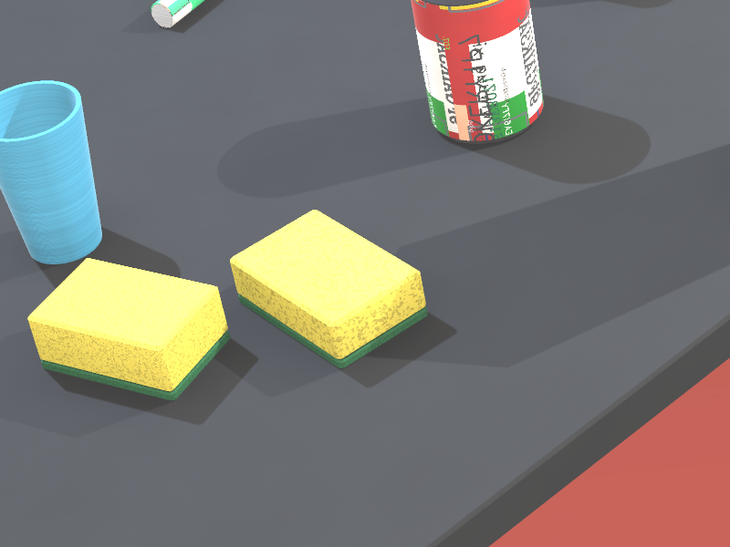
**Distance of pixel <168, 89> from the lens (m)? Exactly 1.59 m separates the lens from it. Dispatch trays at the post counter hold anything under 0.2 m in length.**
1.59

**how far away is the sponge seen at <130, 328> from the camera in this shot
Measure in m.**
1.3

